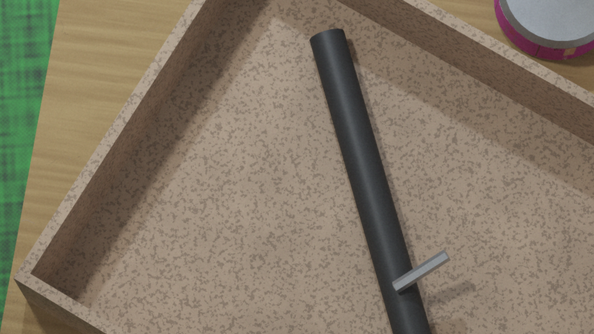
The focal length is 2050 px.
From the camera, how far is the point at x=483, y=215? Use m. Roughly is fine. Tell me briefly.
1.4 metres or so.
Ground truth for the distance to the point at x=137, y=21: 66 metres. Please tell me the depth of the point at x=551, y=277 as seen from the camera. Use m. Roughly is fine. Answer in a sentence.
That's 1.4 metres.
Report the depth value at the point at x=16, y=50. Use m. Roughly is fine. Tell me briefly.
1.4 metres or so.
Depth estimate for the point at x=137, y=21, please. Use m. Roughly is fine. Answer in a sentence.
It looks closer to 1.4 metres, so I'd double-check that 66 metres.
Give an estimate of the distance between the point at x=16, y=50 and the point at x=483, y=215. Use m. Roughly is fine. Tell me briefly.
Approximately 0.3 metres.
